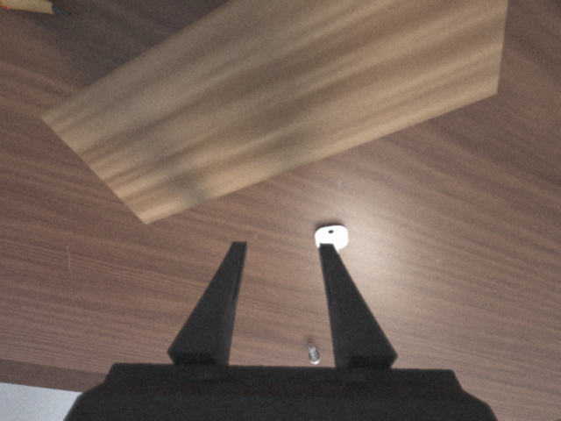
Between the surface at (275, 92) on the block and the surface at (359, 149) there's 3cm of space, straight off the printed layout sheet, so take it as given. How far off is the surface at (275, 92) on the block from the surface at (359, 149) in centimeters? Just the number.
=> 3
